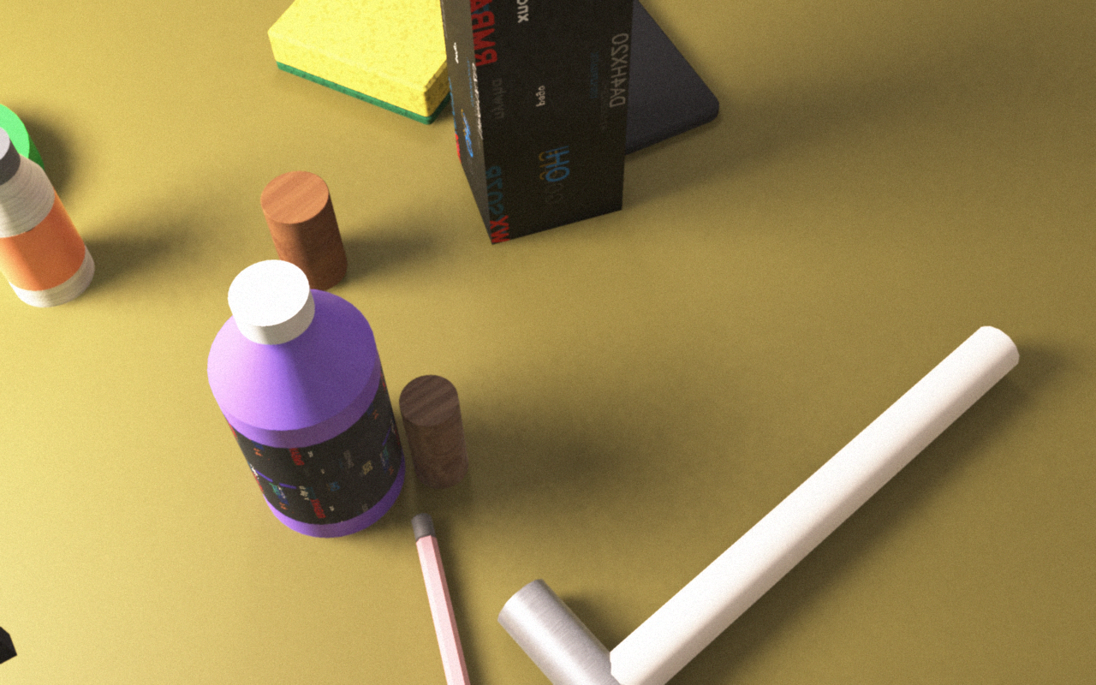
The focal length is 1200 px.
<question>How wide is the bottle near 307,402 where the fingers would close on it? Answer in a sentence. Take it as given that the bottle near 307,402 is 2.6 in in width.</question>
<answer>The width across the bottle near 307,402 works out to 2.6 in.</answer>
